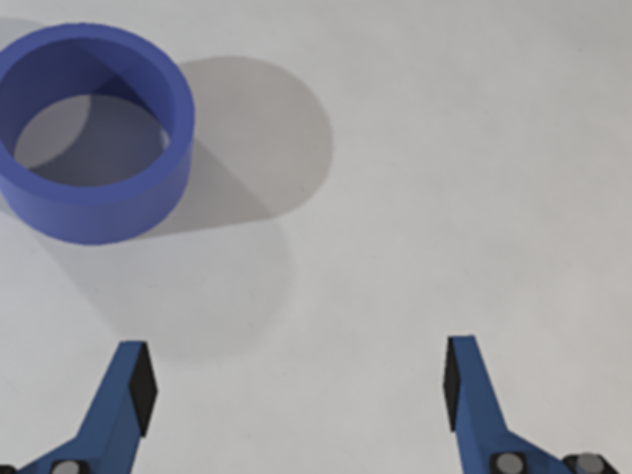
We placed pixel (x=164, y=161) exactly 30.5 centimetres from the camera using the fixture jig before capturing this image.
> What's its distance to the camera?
30.5 centimetres
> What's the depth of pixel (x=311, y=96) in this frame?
39.1 centimetres
